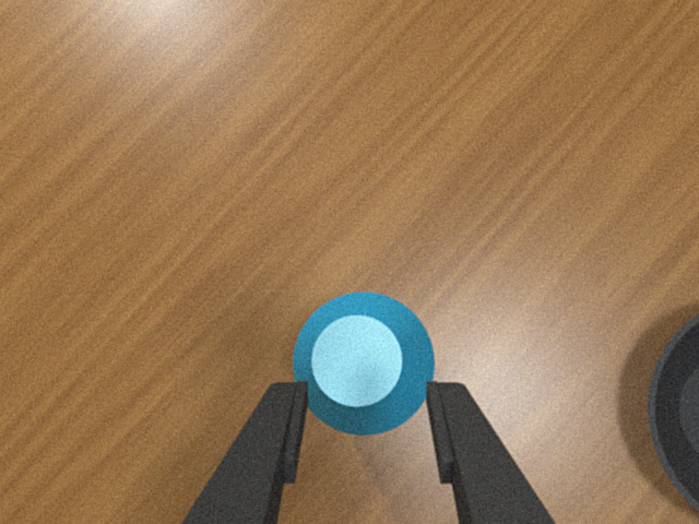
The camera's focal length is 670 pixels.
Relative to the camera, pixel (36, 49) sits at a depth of 39.5 centimeters.
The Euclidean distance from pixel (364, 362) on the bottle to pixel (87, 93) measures 26.5 centimeters.
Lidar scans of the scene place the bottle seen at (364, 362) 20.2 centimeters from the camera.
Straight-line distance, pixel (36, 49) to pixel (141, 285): 14.5 centimeters.
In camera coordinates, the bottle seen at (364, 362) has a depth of 20.2 centimeters.
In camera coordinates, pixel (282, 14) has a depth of 35.4 centimeters.
